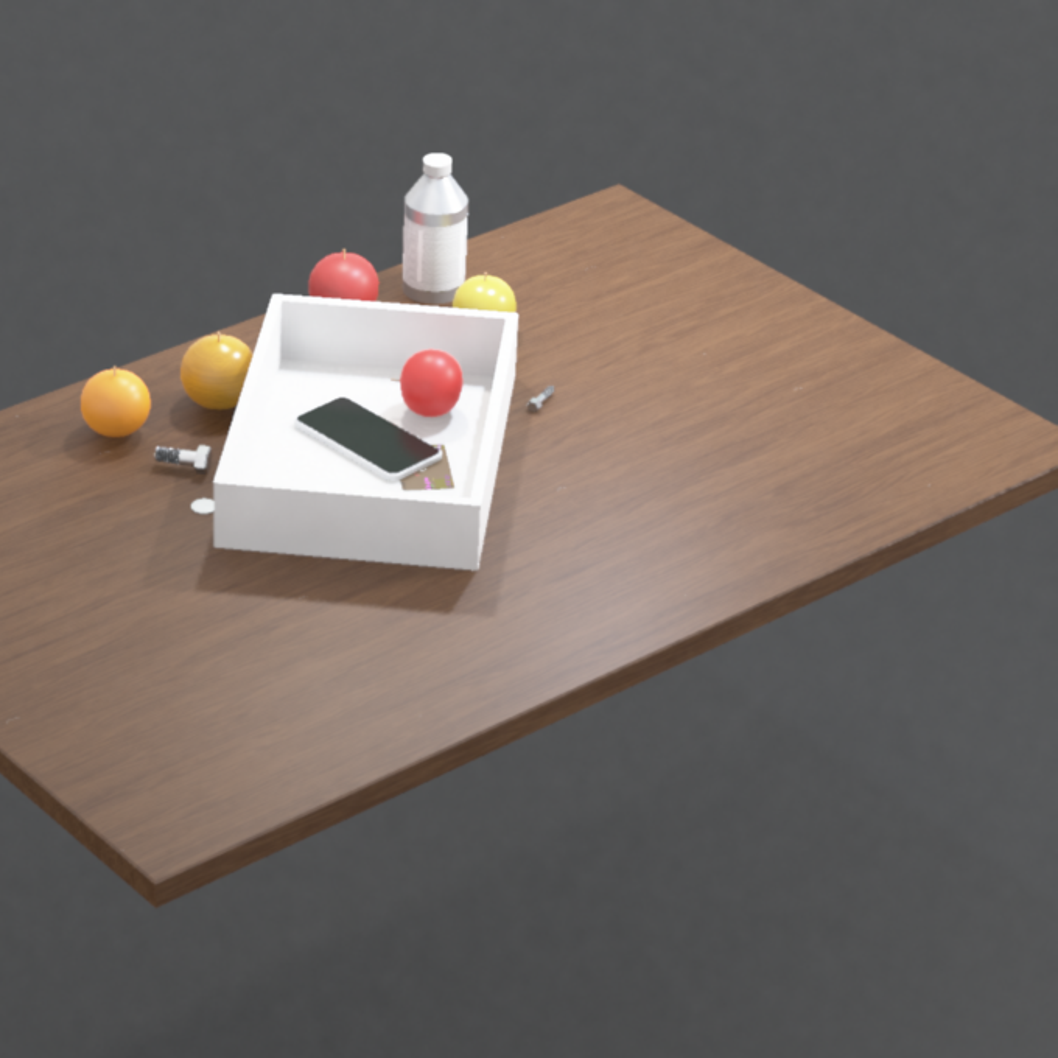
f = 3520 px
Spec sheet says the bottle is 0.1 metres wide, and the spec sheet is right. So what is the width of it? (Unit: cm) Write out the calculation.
True size ≈ 10.0 cm (as stated)
Answer: 10.0 cm
